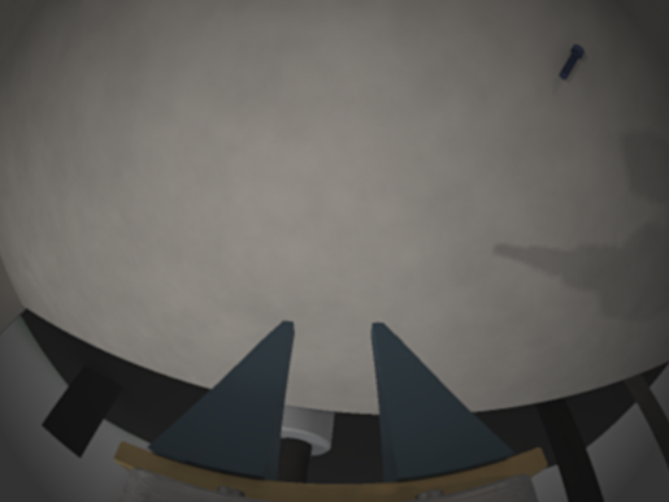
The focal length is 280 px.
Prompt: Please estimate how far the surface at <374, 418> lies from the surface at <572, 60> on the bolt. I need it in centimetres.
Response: roughly 198.8 cm

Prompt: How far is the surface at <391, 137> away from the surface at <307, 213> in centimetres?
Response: They're about 6.8 cm apart.

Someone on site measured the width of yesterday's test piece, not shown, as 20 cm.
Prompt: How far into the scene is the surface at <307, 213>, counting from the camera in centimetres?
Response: Its depth is about 16.8 cm.

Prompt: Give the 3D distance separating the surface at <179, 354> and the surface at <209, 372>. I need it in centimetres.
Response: They're about 3.9 cm apart.

